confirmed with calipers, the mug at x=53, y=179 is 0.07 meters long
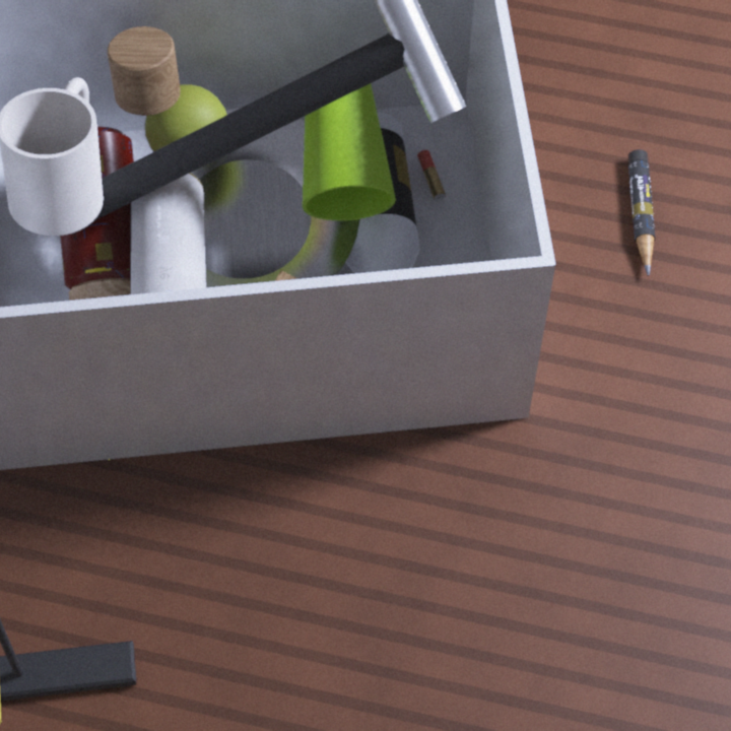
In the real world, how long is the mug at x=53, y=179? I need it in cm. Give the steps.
True size = 7.0 cm (from the question)
There's nothing to calculate: the length is 7.0 cm.
